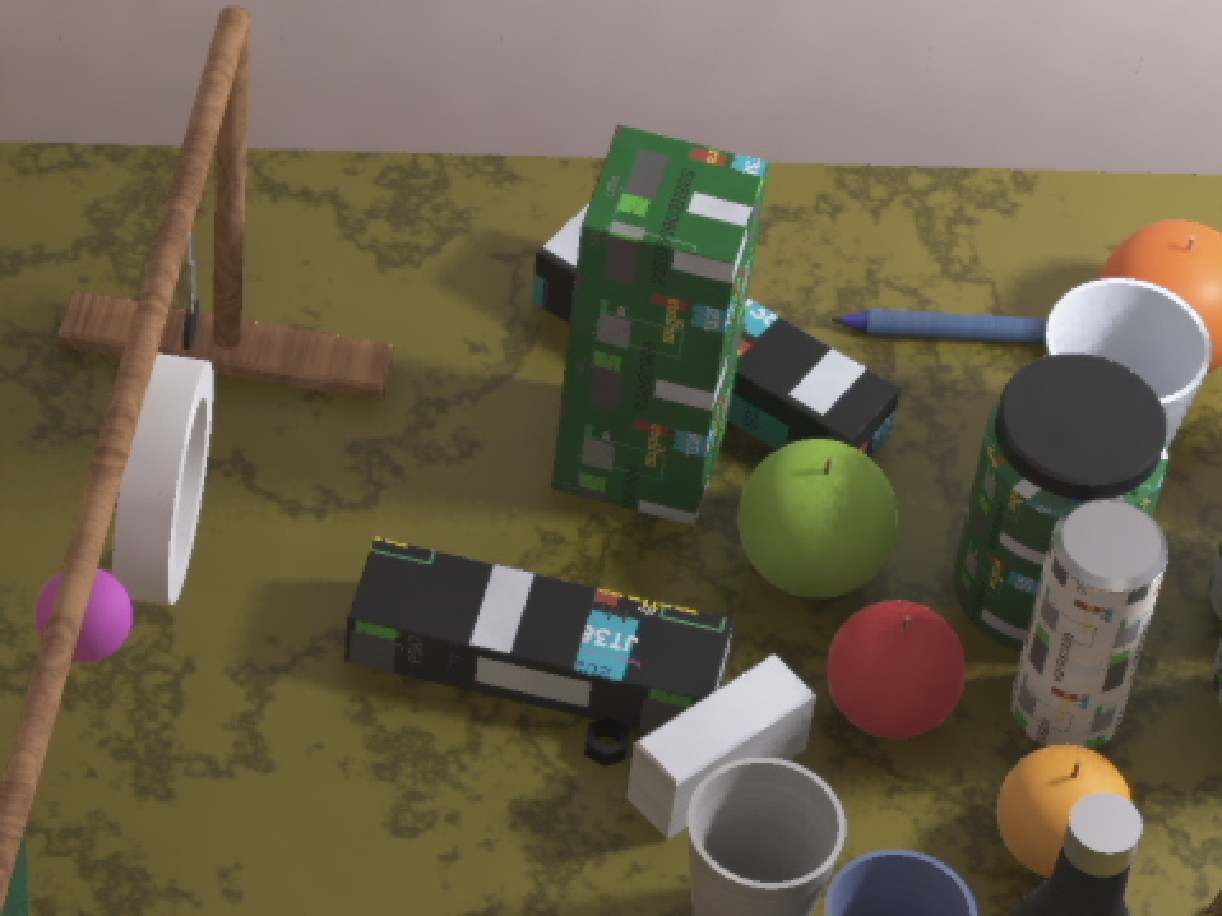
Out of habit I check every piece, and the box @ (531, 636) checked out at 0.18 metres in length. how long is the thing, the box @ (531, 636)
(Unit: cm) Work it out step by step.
Real size ≈ 18.0 cm, as given
No estimate is needed, so the answer is 18.0 cm.
